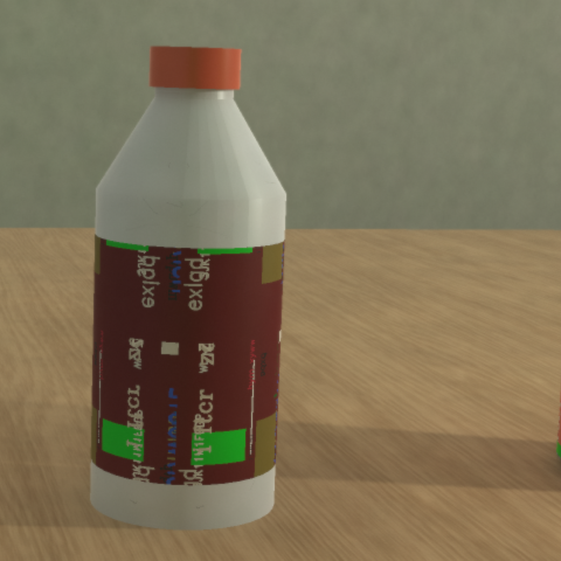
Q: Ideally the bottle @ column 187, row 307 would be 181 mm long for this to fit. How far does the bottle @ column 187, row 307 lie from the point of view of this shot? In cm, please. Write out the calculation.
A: Physical span ≈ 15.4 cm
Opposite edges: (182, 528), (195, 47)
Apparent span = sqrt((195 - 182)^2 + (528 - 47)^2) = 481 px
Focal length ≈ 1370 px
Distance from the camera = focal length * physical span / apparent span = 1370 * 15.4 / 481 = 43.9 cm
